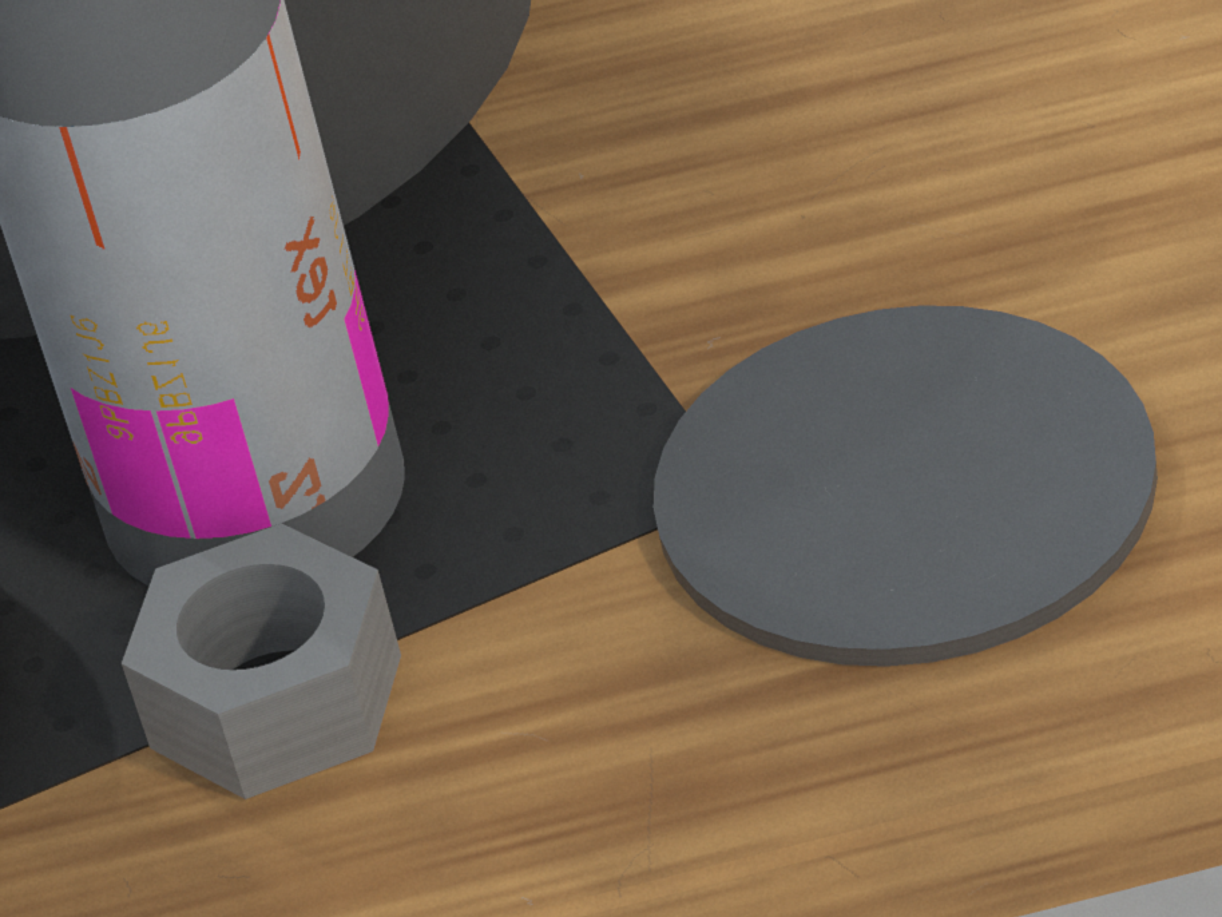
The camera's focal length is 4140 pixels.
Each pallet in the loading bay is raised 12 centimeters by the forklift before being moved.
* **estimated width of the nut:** 4.4 centimeters
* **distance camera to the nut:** 66.7 centimeters
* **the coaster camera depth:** 70.8 centimeters
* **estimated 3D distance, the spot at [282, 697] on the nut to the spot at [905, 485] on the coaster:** 11.4 centimeters
